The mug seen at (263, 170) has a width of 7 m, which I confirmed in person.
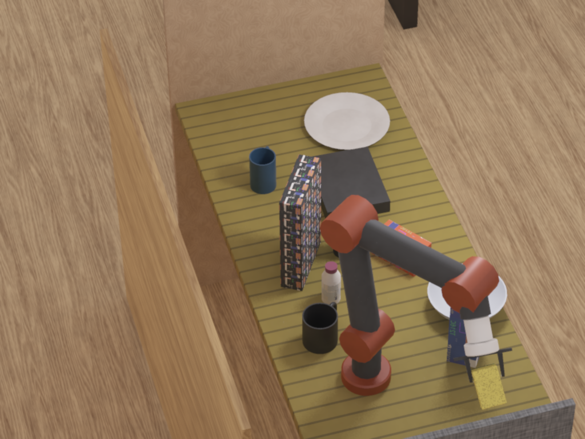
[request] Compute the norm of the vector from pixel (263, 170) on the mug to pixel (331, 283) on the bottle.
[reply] 43 cm.
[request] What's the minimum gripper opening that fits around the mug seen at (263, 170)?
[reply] Roughly 7 cm. The 7 m figure must have the wrong number or unit.
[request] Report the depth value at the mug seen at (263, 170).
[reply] 501 cm.
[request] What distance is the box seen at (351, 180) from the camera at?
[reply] 505 cm.
